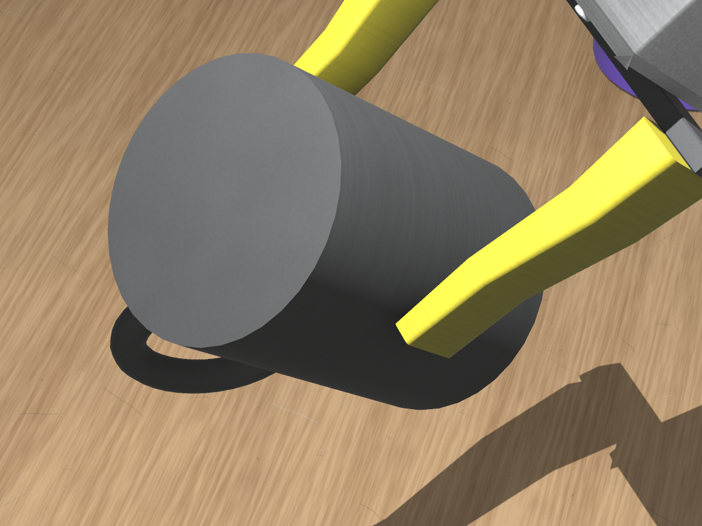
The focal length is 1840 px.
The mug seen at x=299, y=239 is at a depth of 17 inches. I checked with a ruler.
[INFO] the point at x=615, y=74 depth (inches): 39.8
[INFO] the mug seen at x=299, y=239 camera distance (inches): 17
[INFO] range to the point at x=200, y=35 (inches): 41.5
